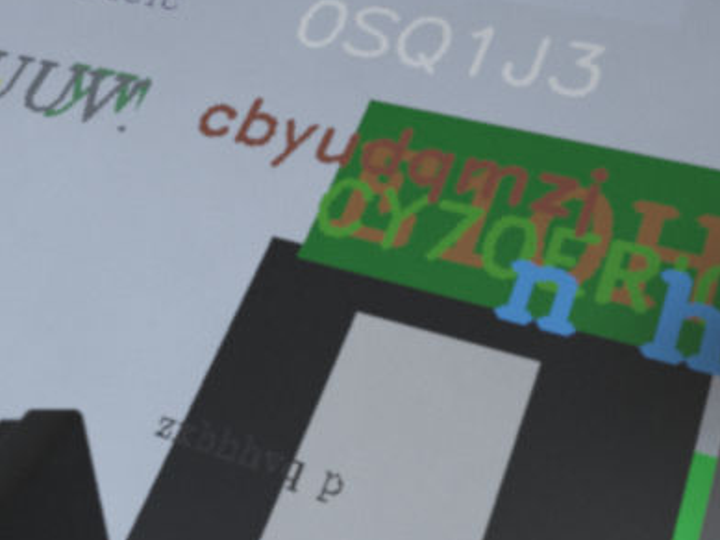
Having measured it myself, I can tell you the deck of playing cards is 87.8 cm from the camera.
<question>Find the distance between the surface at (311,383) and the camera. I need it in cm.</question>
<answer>Around 18.7 cm.</answer>
